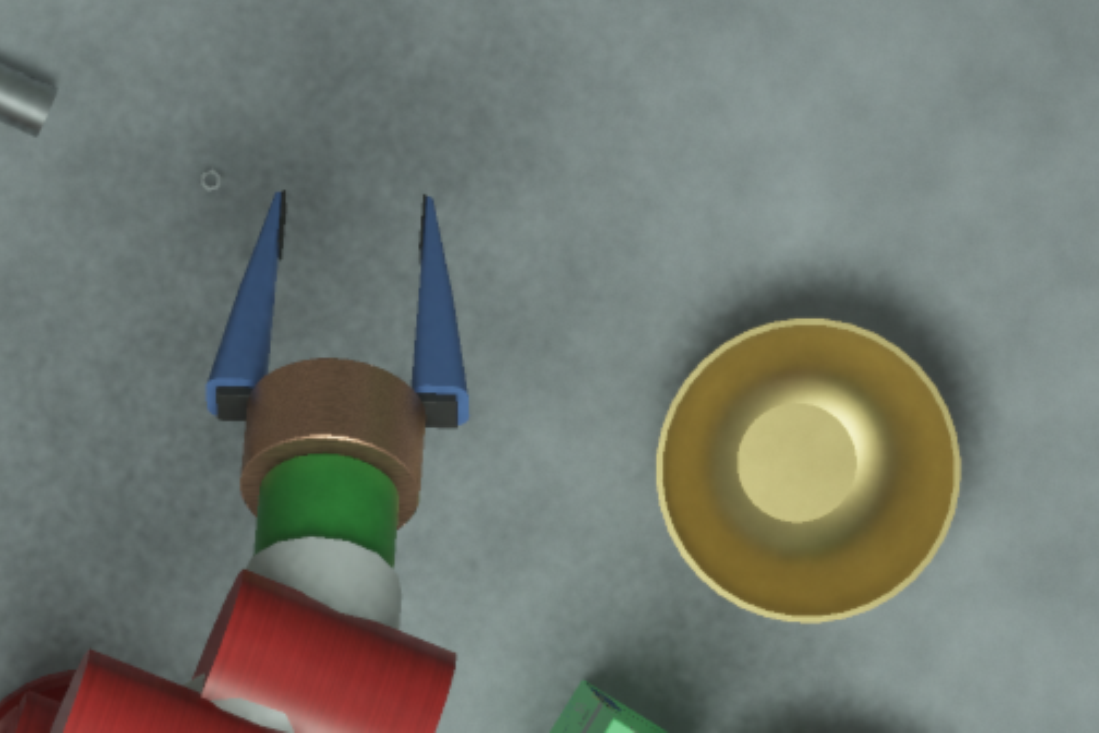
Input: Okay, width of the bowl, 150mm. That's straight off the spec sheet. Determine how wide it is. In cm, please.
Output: Using the given value, 15 centimeters.
